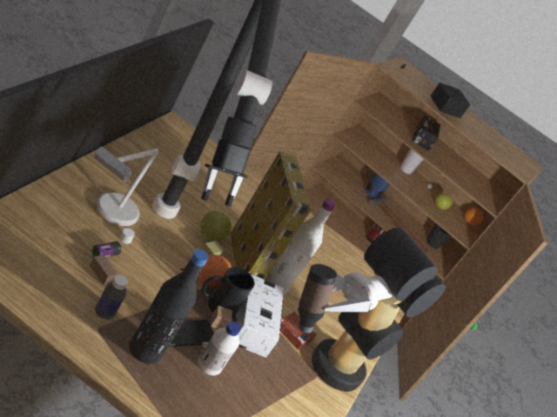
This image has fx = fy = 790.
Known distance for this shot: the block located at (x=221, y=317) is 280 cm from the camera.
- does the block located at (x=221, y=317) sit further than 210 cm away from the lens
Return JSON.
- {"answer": true}
